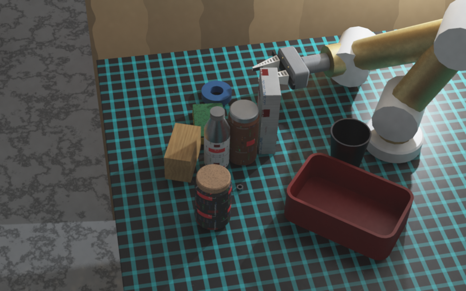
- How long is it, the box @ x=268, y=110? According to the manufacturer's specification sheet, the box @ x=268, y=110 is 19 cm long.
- 19 cm
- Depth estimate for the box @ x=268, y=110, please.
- approximately 161 cm
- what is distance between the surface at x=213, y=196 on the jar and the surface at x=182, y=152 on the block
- approximately 17 cm
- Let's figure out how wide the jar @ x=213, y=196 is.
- approximately 7 cm
